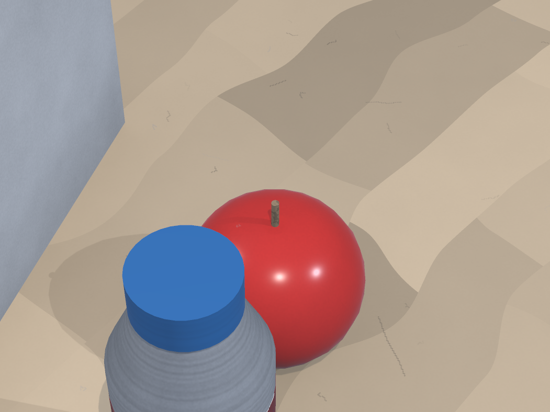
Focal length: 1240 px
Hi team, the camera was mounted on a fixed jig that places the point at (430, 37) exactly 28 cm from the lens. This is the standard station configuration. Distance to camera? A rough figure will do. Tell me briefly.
28 cm, as you mentioned.
